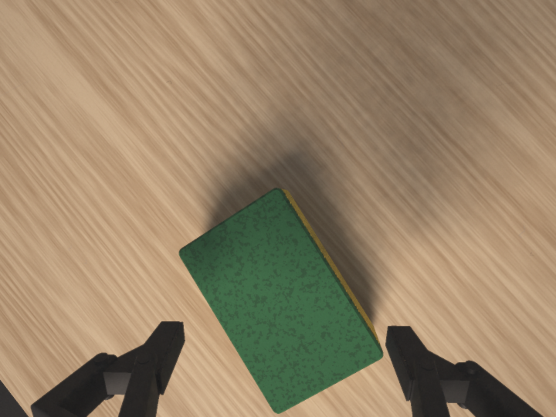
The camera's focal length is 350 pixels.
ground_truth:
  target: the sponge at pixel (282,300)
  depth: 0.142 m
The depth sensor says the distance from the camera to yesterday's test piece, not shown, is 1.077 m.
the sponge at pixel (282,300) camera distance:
0.142 m
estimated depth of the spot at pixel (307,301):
0.141 m
